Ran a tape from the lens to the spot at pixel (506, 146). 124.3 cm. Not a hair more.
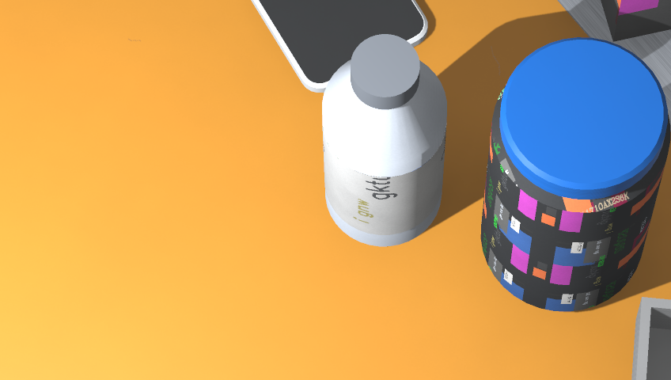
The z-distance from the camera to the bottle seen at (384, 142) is 127.9 cm.
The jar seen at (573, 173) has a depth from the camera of 122.6 cm.
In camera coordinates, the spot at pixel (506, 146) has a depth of 124.3 cm.
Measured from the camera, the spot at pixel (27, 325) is 137.2 cm away.
